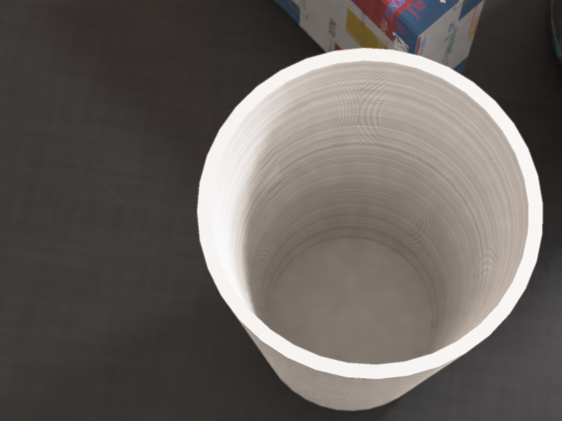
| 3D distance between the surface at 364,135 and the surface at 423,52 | 0.041 meters |
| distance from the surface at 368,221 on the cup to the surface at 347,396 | 0.067 meters |
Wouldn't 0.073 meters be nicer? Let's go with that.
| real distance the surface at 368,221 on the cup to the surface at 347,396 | 0.067 meters |
